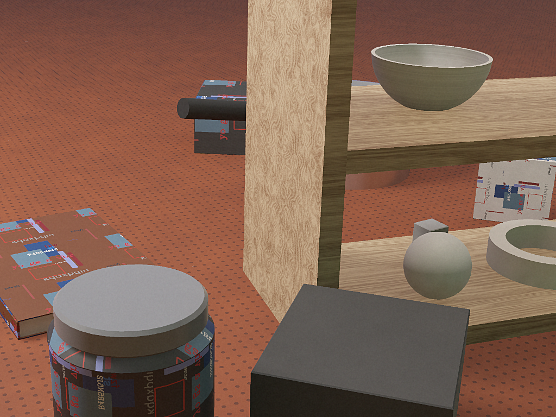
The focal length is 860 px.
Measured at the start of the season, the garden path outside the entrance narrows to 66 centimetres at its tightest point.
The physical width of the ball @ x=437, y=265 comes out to 5.5 centimetres.
